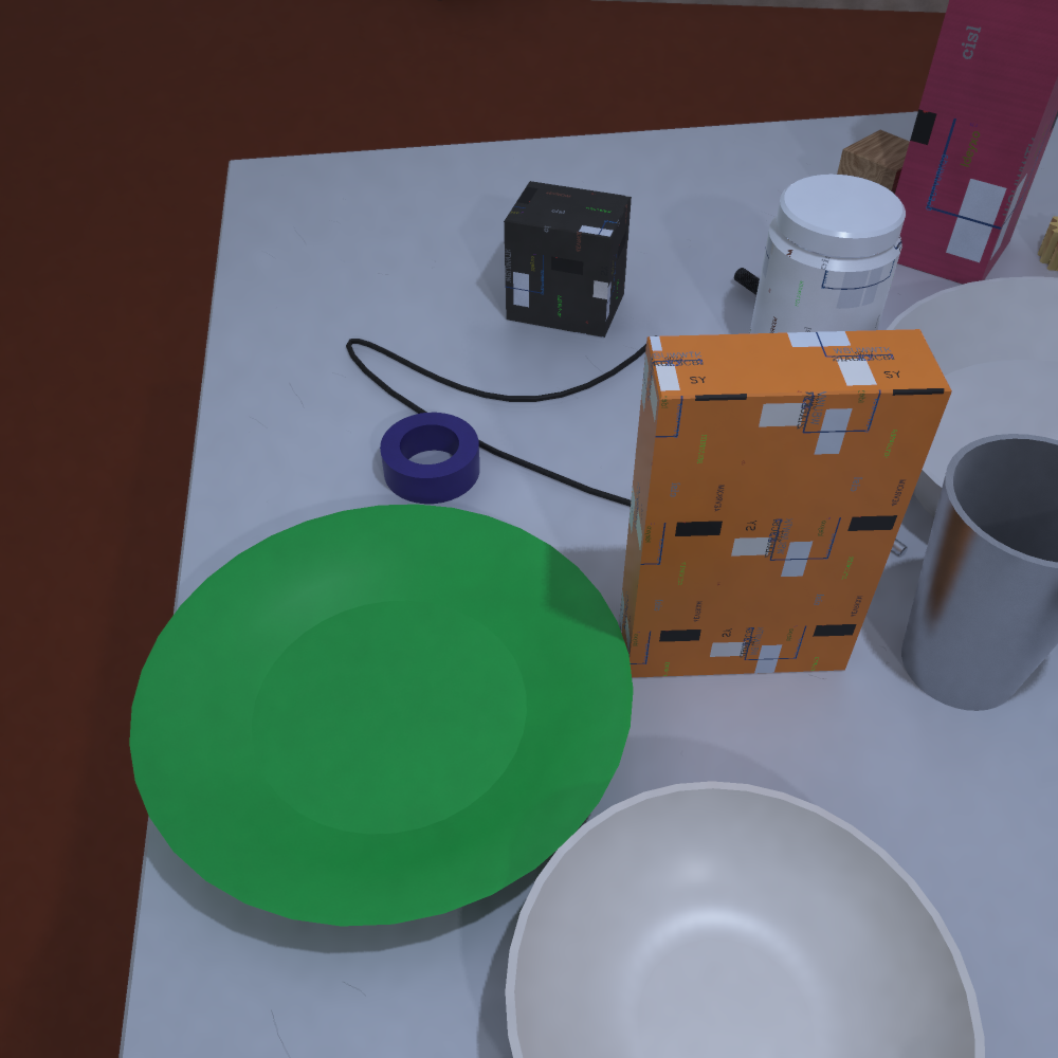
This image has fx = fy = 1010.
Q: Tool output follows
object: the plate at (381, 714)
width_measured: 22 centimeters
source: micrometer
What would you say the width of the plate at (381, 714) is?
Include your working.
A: Actual span ≈ 22.0 cm (as stated)
There's nothing to calculate: the width is 22.0 cm.
